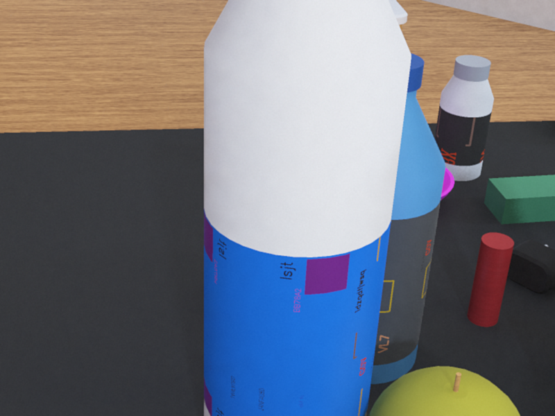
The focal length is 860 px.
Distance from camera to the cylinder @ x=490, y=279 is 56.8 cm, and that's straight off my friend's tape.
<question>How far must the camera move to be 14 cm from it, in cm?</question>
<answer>42.8 cm</answer>
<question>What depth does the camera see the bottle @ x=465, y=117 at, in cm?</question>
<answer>74.3 cm</answer>
